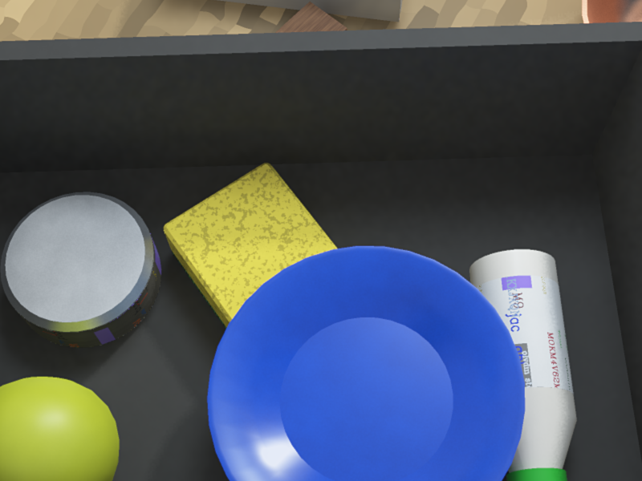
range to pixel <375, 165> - 0.604 meters
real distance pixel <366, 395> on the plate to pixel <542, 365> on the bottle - 0.091 meters
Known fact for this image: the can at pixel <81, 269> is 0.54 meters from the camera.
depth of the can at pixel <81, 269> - 0.54 meters
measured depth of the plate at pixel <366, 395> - 0.5 meters
